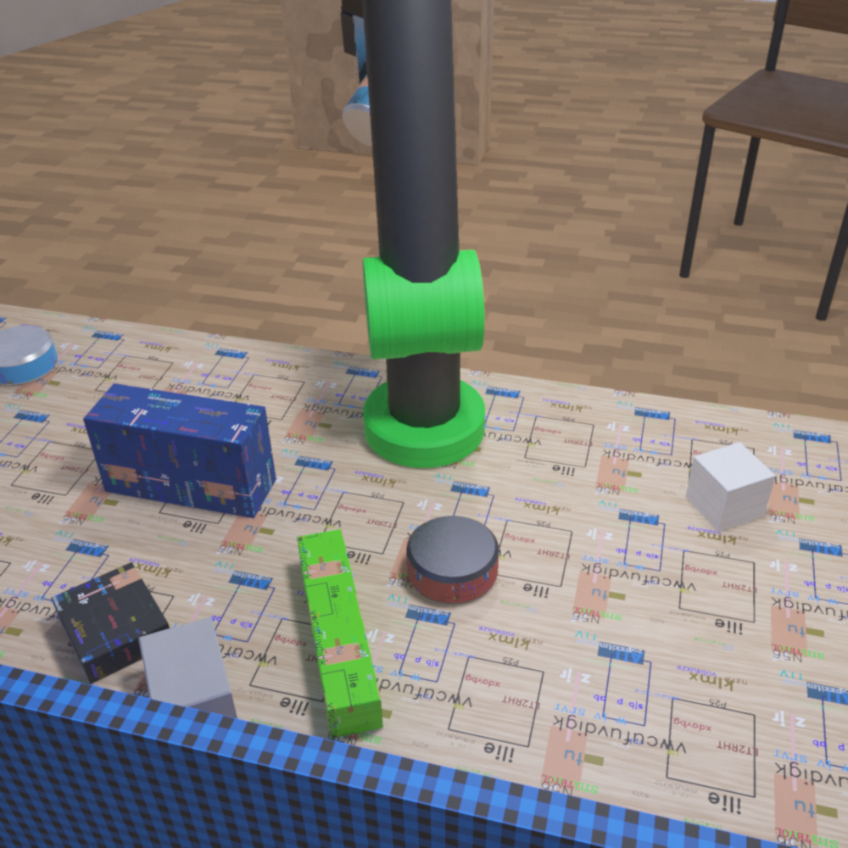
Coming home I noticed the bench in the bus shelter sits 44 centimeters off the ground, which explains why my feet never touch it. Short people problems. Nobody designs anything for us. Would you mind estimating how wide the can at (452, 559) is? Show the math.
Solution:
Distance ≈ 86.1 cm
Opposite edges: (406, 559), (498, 559)
Apparent size = 498 - 406 = 92 px
Focal length ≈ 960 px
Real size = distance × apparent size / focal length = 86.1 × 92 / 960 = 8.3 cm
